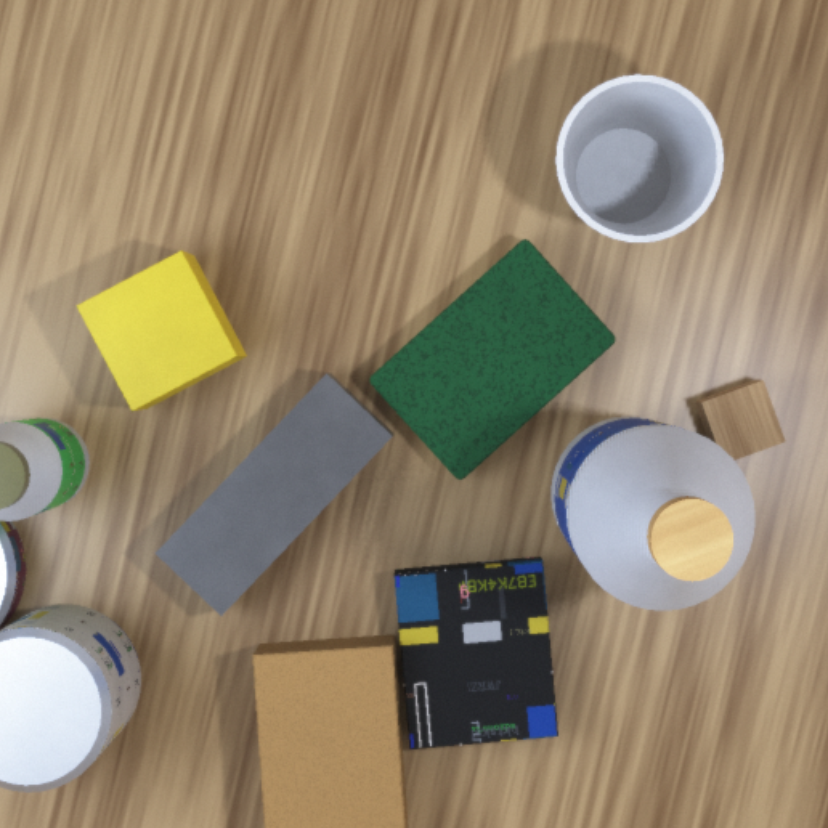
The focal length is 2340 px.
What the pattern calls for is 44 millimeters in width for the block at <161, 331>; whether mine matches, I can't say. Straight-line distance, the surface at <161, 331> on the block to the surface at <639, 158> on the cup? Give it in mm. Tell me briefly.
Straight line: 248 millimeters.
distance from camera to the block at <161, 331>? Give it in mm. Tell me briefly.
1094 millimeters.
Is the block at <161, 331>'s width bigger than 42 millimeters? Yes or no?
Yes
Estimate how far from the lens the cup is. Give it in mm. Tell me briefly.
Estimated at 1143 millimeters.
